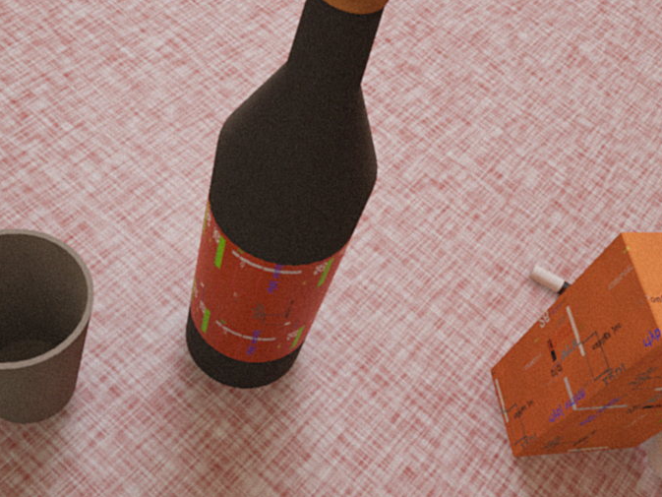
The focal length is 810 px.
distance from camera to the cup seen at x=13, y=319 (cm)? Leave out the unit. 46.5
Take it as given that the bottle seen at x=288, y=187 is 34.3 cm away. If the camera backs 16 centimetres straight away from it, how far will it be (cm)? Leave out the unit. 50.3
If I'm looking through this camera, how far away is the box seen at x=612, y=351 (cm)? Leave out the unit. 42
